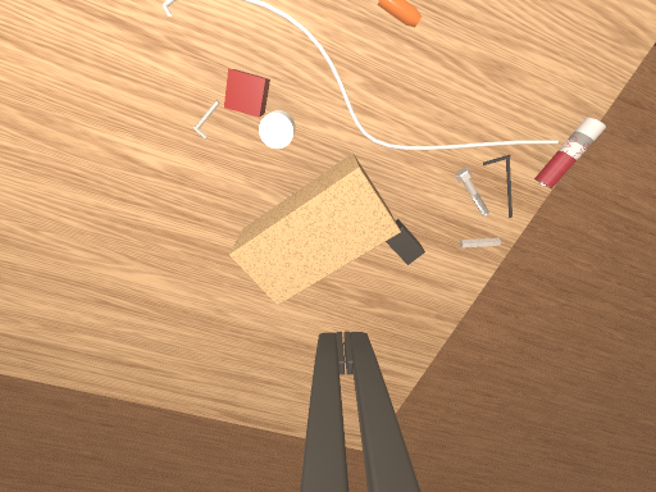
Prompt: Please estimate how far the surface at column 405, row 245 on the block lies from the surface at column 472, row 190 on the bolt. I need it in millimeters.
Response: ~83 millimetres

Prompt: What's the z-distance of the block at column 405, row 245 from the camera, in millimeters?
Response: ~334 millimetres

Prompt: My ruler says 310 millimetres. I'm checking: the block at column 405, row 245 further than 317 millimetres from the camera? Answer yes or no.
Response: No

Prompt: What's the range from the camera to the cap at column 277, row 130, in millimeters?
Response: ~257 millimetres

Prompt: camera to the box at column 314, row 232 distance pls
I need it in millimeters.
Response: ~265 millimetres

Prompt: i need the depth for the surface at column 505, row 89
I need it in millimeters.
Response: ~270 millimetres

